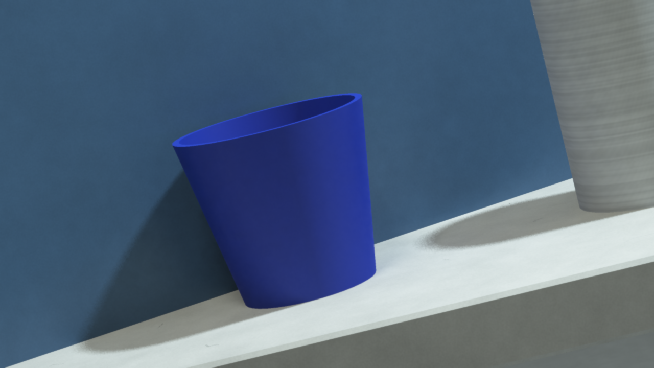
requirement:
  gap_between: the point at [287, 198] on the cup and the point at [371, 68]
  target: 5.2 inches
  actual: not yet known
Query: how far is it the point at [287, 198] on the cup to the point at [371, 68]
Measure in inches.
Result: 4.9 inches.
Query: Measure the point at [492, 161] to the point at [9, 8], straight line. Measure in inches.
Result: 9.8 inches.
